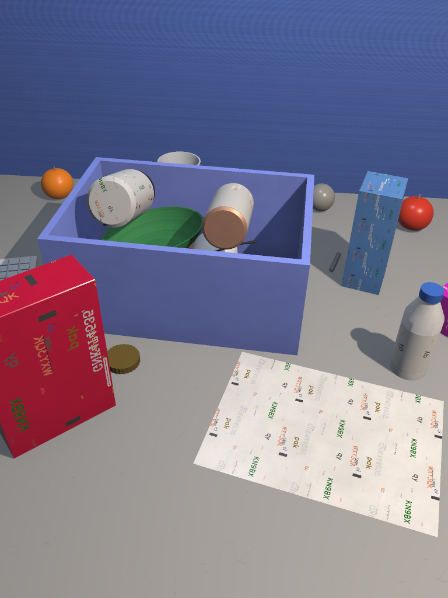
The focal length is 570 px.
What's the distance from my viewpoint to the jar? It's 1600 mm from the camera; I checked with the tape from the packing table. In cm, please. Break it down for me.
Depth ≈ 160.0 cm (given)
No estimate is needed, so the answer is 160.0 cm.
